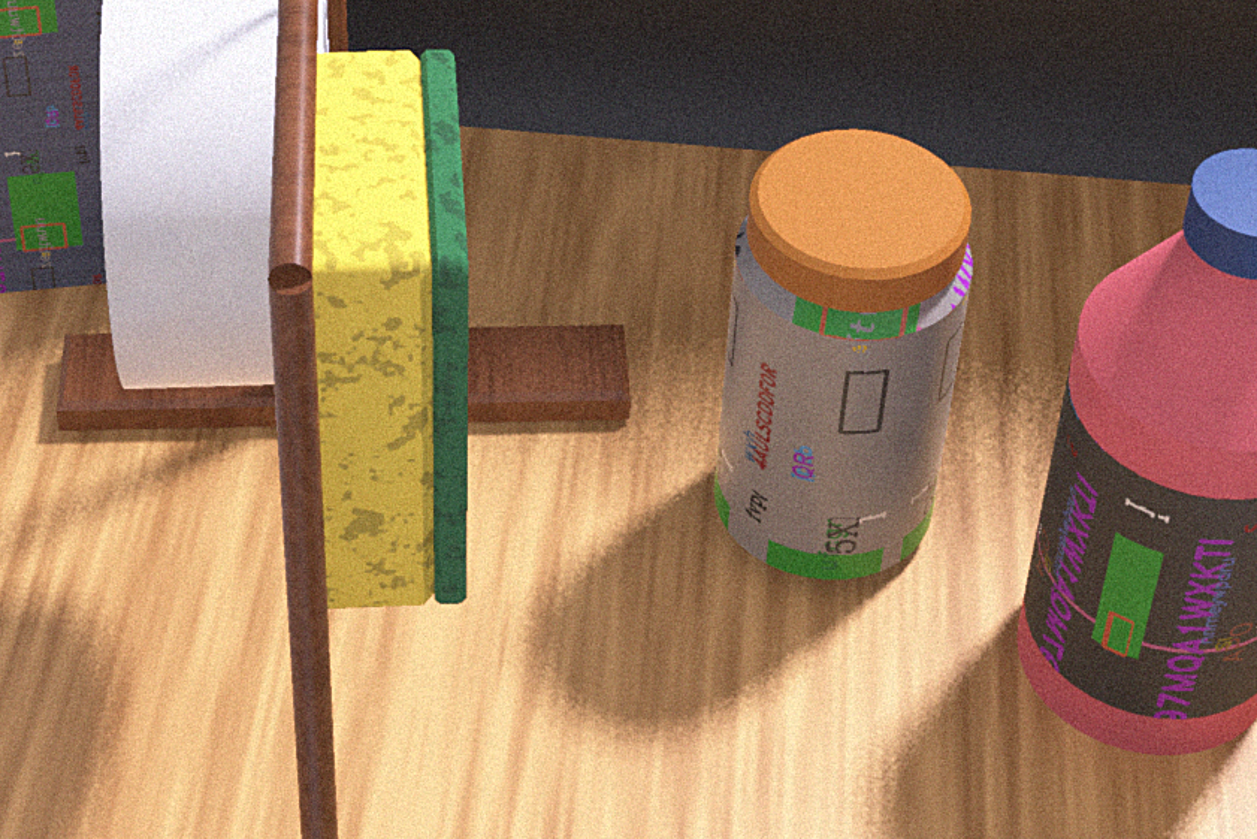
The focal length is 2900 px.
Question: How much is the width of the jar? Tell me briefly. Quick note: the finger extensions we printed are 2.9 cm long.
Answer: Something like 5.8 cm.

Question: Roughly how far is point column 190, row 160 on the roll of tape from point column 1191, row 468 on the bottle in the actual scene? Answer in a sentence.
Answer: They're about 24.1 cm apart.

